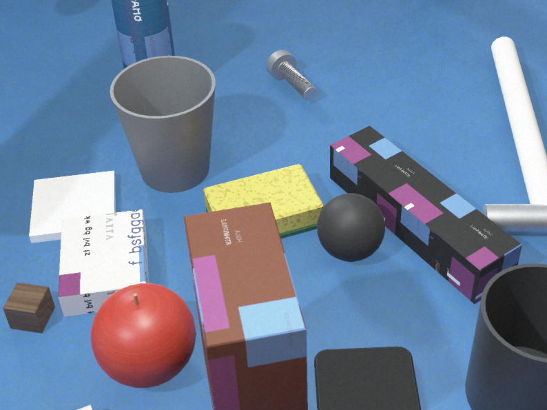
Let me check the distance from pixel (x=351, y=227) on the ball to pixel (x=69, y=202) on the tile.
0.262 m
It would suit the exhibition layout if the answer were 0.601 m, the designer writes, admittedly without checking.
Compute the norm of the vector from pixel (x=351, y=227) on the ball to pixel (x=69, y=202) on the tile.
0.262 m
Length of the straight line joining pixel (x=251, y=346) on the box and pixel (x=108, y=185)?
0.366 m
